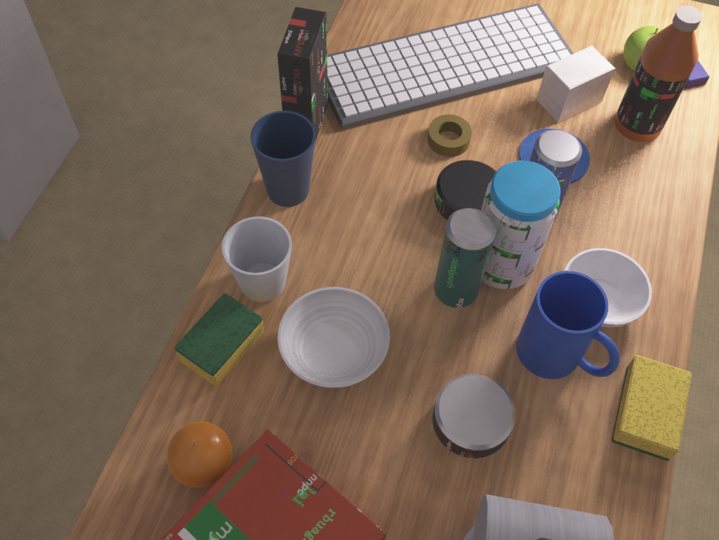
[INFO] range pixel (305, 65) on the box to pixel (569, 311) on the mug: 414mm.
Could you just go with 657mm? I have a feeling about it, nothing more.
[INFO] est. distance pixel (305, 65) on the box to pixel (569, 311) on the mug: 414mm.
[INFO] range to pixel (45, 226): 2092mm.
